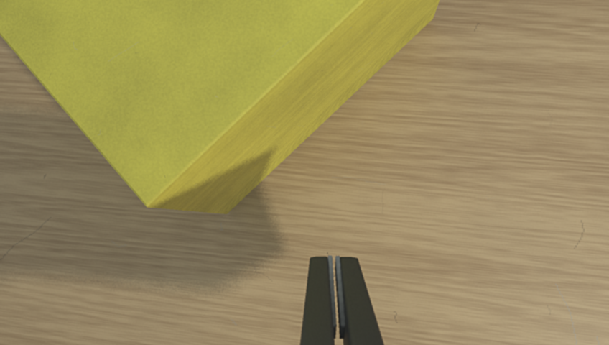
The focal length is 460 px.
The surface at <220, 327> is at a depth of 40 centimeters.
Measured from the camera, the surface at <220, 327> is 40 centimeters away.
